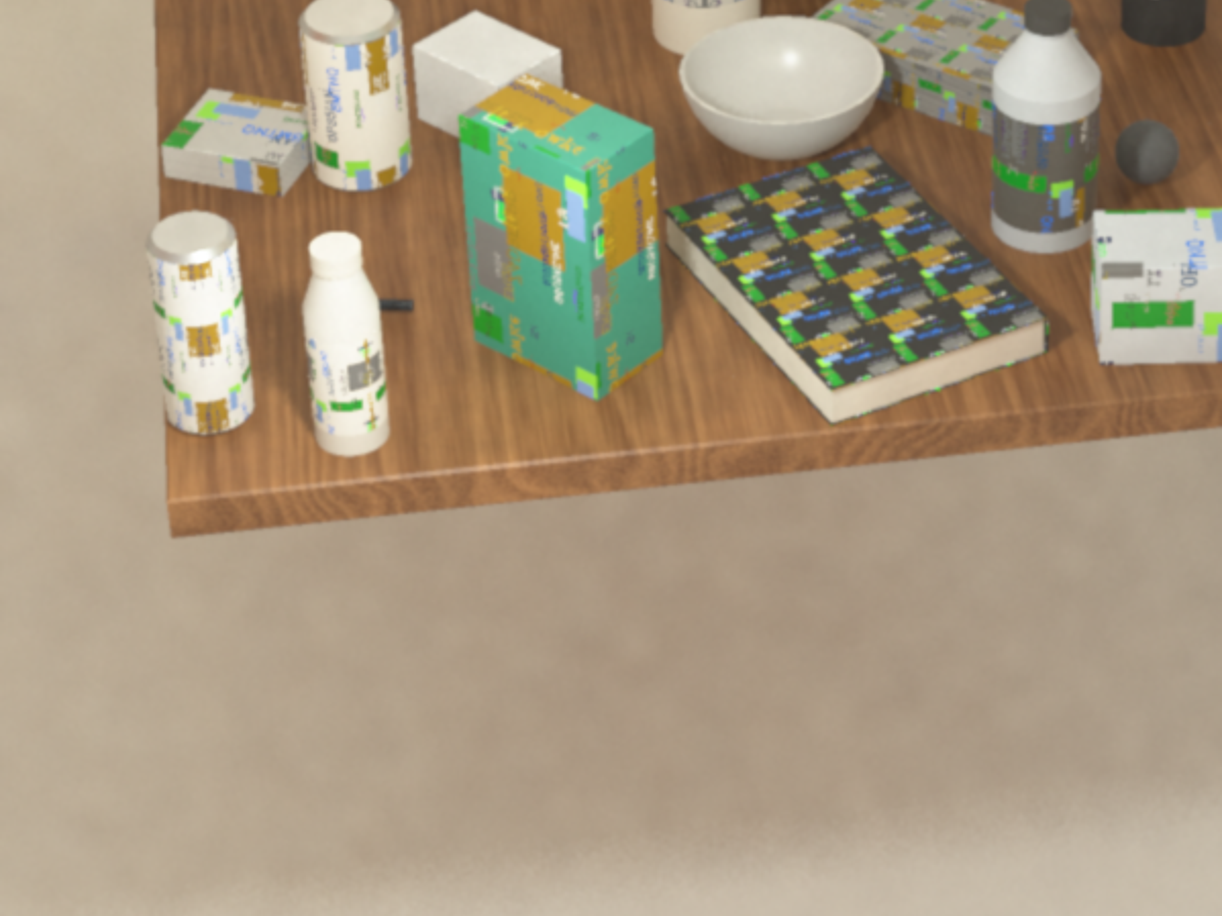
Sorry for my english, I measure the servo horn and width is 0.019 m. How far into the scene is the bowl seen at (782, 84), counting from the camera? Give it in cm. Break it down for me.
Actual size ≈ 13.1 cm
Edge pixels: (684, 88), (878, 88)
Apparent size = 878 - 684 = 194 px
Focal length ≈ 3970 px
Depth = focal length · actual size / apparent size = 3970 · 13.1 / 194 = 268.1 cm
